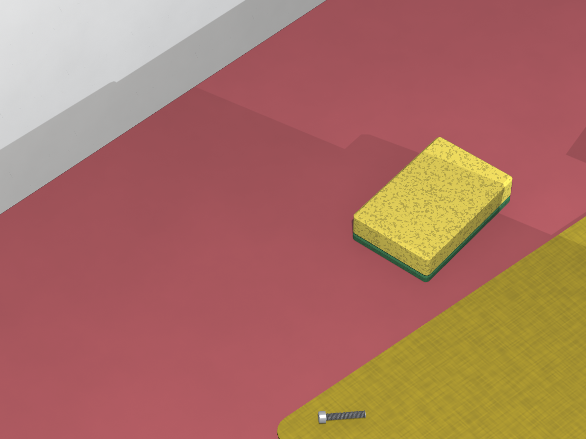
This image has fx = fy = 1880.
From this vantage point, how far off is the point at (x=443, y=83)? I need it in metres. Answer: That's 1.42 m.
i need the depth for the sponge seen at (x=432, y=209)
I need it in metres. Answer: That's 1.3 m.
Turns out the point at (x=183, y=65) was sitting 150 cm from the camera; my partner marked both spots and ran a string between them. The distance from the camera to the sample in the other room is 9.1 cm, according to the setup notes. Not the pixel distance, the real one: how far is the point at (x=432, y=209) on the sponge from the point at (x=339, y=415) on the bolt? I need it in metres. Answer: Straight line: 0.18 m.
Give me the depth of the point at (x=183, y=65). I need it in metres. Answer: 1.5 m.
